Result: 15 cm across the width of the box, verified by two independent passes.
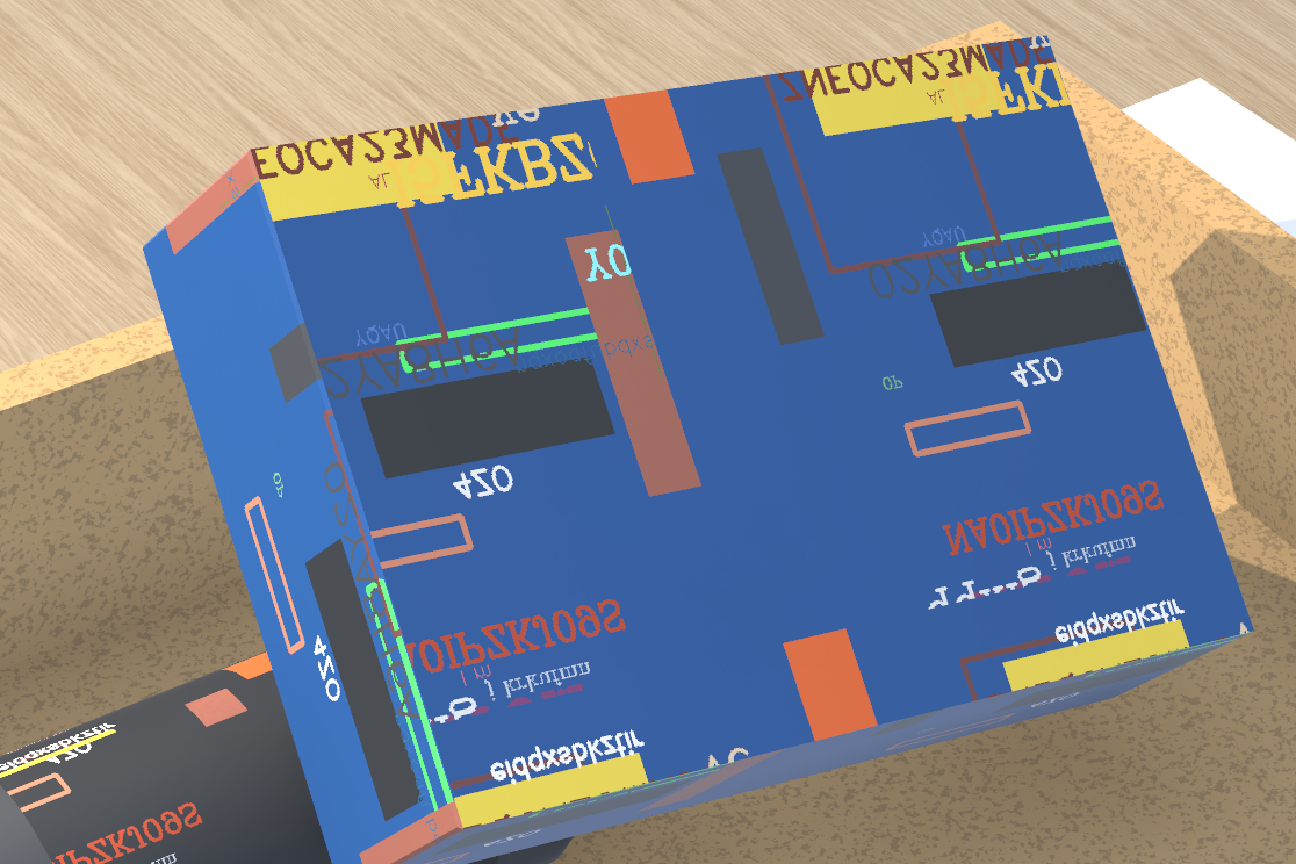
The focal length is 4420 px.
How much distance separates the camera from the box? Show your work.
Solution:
Actual span ≈ 15.0 cm (as stated)
Endpoints: (610, 98), (786, 781)
Span in pixels = √((786 − 610)² + (781 − 98)²) = 705 px
Depth = focal length × actual span / span in pixels = 4420 × 15.0 / 705 = 94.0 cm
